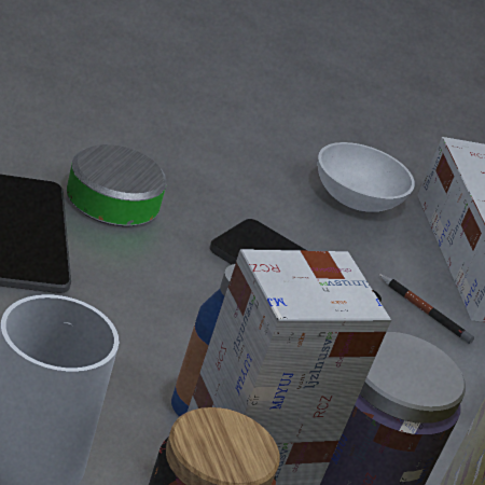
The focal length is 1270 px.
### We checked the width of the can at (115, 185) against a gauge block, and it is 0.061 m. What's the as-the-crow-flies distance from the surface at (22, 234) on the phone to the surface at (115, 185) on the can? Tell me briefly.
0.072 m

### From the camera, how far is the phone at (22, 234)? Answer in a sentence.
The camera is 0.773 m from the phone at (22, 234).

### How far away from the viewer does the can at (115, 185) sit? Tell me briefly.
0.804 m.

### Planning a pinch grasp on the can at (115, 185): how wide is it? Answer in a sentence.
I'll go with the given 0.061 m.

